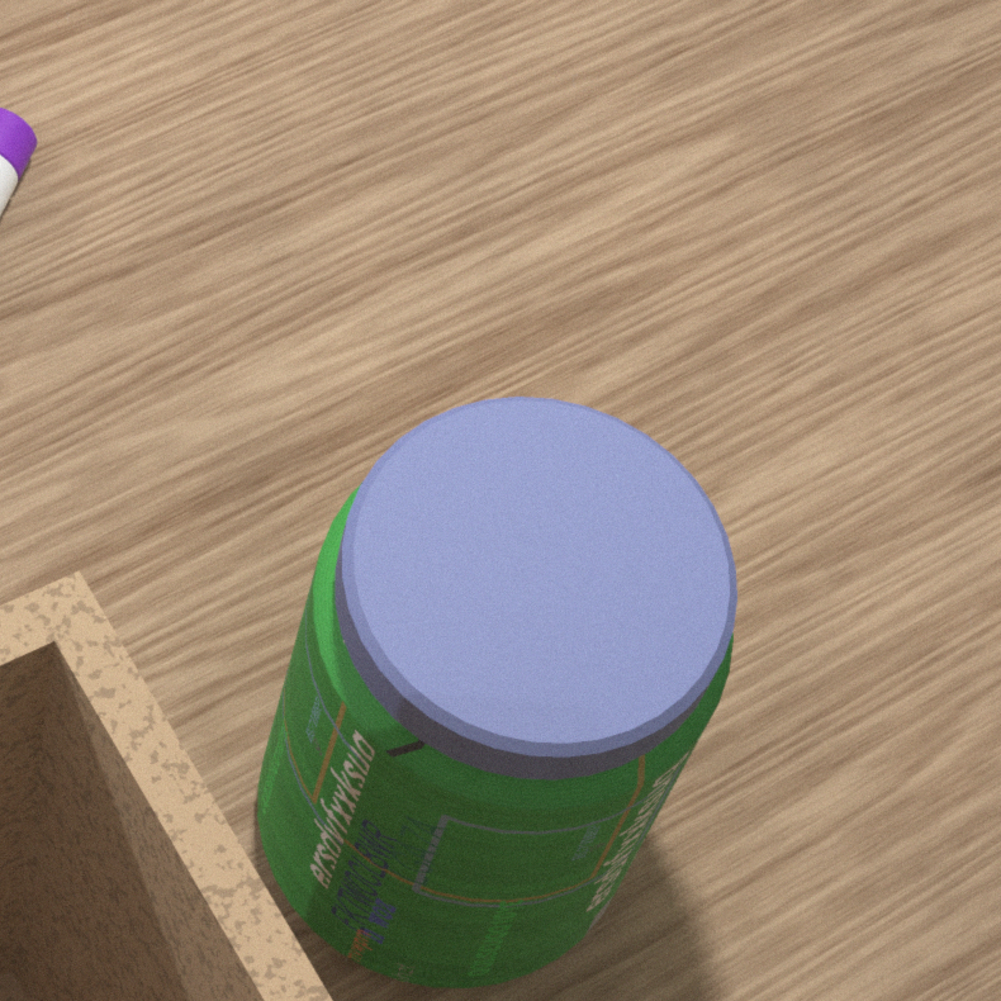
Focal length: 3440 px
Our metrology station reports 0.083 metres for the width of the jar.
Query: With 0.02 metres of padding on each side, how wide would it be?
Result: It works out to 0.123 metres.
